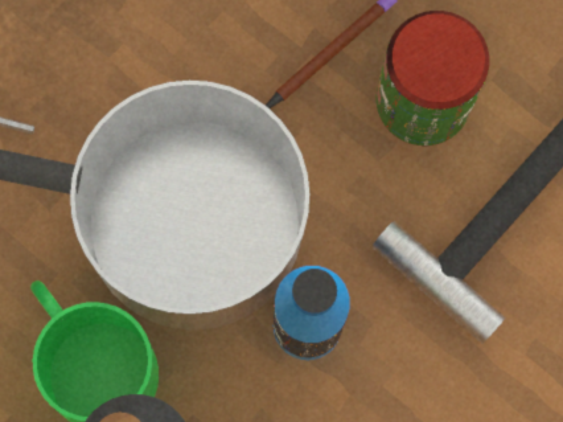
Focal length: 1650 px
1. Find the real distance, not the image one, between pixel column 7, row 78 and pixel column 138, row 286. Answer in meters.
0.196
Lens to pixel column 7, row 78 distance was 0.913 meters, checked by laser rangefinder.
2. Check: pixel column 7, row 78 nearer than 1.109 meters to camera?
Yes
